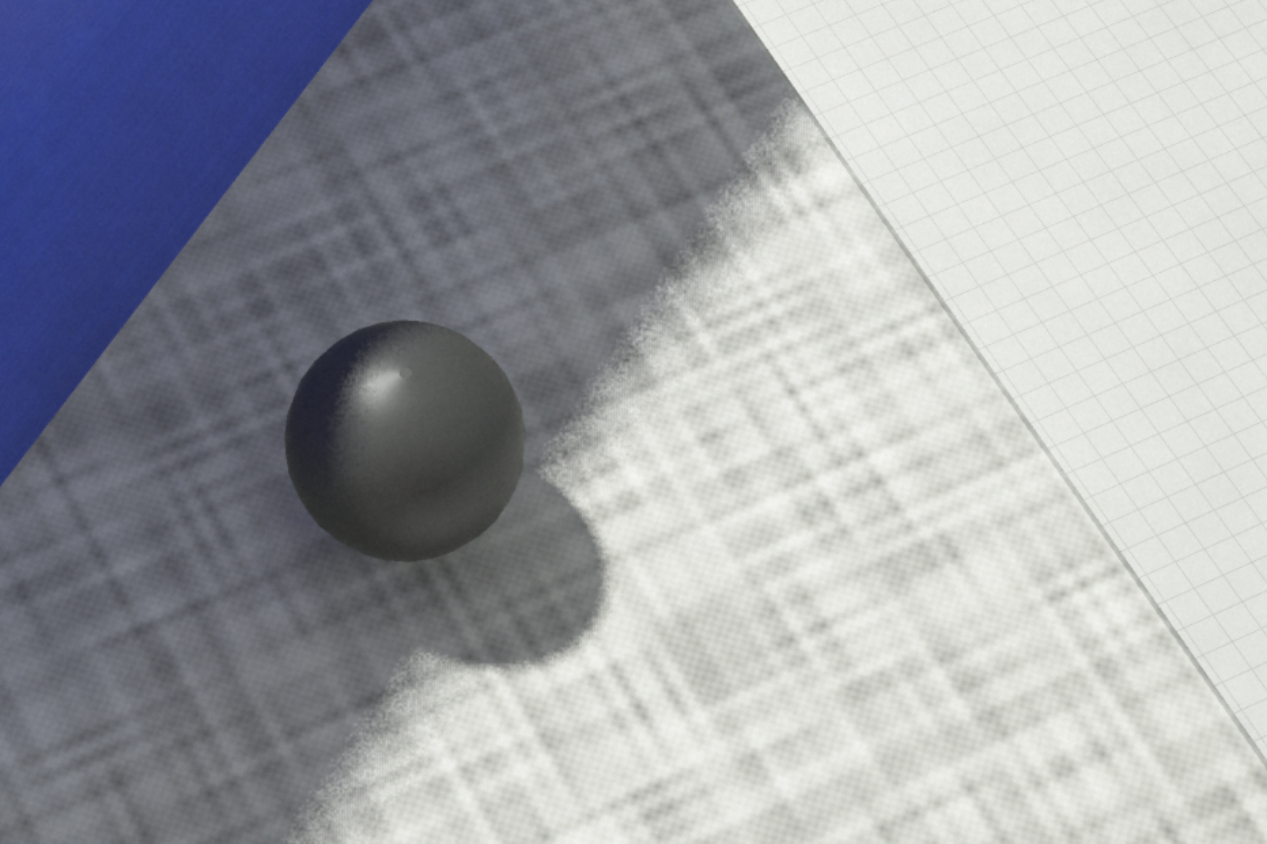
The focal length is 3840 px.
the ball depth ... 63.7 cm
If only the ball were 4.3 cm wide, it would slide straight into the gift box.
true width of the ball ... 4 cm
